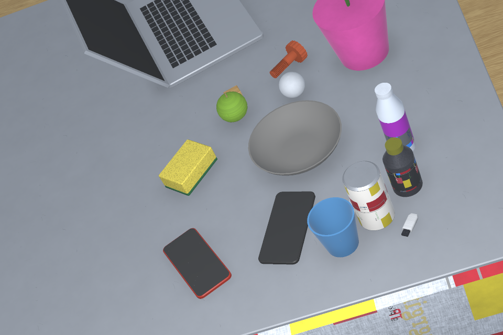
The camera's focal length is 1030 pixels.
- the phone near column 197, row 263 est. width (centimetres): 7
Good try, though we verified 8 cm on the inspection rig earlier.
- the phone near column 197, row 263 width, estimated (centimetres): 8
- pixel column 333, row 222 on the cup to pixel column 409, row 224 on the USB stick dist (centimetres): 15
